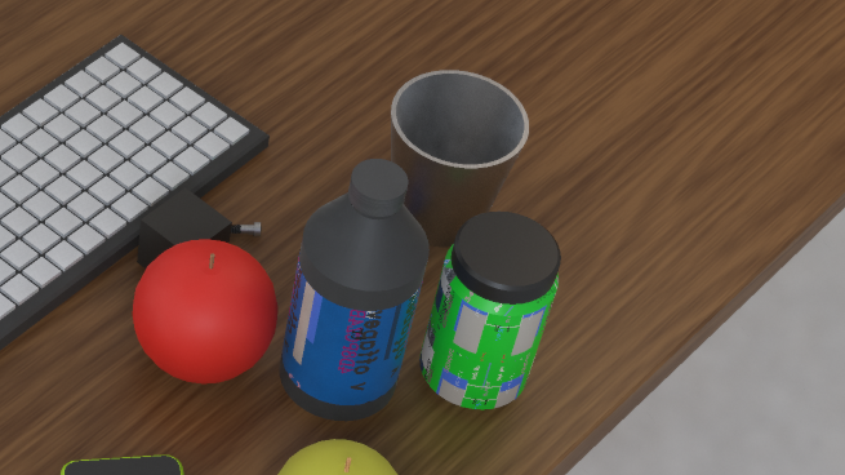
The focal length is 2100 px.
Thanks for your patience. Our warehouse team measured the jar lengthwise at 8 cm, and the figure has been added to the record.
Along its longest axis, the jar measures 8 cm.
